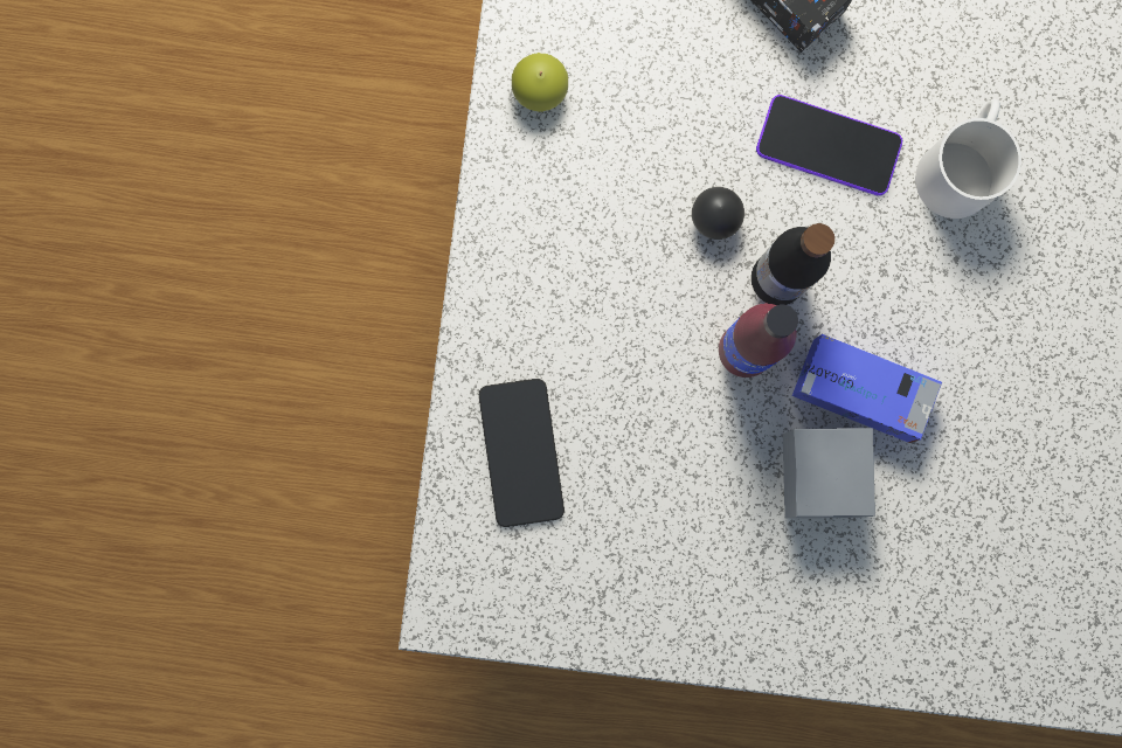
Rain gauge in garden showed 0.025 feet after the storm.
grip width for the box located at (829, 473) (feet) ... 0.3
